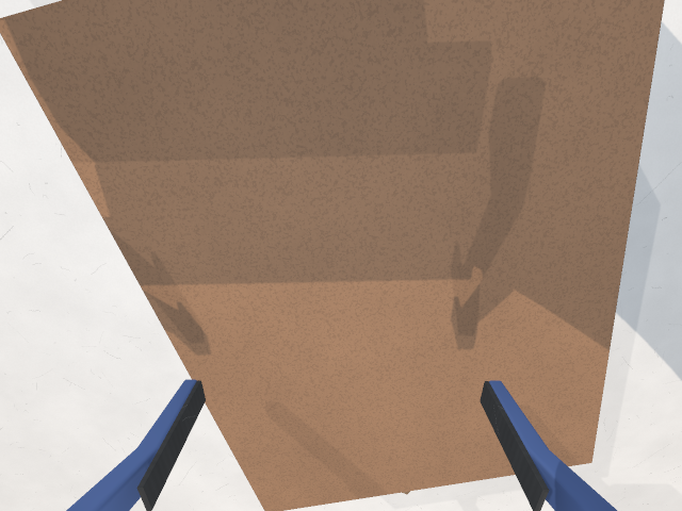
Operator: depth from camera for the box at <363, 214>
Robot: about 104 mm
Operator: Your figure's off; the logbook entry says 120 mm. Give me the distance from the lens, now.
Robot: 120 mm
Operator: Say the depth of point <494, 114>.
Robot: about 107 mm
